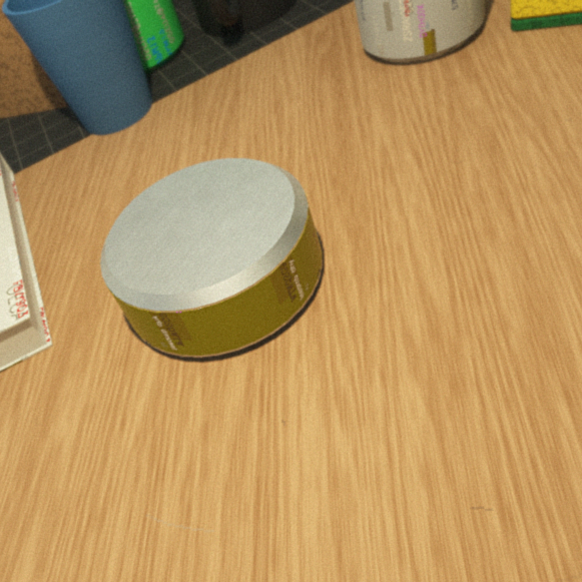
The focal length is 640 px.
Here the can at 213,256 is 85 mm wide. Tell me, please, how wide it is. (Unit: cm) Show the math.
Physical size ≈ 8.5 cm (from the question)
There's nothing to calculate: the width is 8.5 cm.
